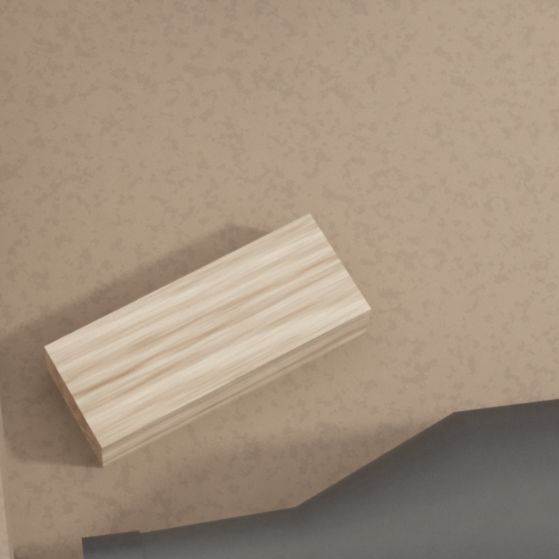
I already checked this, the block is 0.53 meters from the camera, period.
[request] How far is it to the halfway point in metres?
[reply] That would be 0.265 meters.
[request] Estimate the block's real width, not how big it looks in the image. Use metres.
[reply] 0.034 meters wide.
